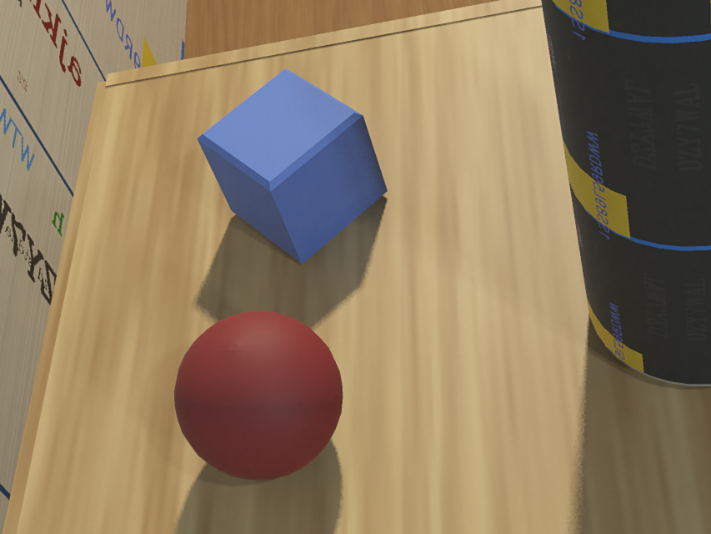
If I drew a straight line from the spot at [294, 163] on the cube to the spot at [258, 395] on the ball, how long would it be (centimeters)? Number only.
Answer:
7.3
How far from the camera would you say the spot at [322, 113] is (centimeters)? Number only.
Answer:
32.3
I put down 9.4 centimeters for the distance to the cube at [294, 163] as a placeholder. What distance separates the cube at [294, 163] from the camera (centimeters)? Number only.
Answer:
31.4
